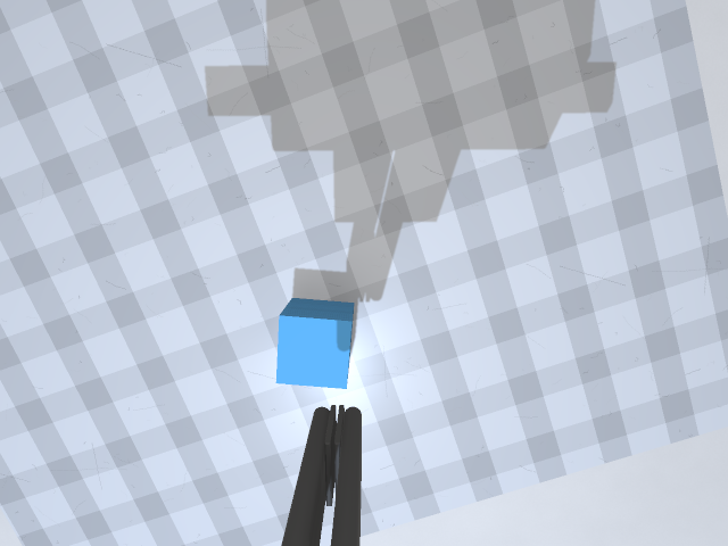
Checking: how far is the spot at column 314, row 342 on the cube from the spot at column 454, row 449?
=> 103 mm
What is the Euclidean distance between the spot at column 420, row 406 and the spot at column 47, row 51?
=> 242 mm
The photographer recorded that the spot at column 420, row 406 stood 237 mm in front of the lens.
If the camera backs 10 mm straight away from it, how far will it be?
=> 247 mm
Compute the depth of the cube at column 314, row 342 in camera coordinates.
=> 195 mm
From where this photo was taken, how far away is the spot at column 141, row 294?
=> 226 mm
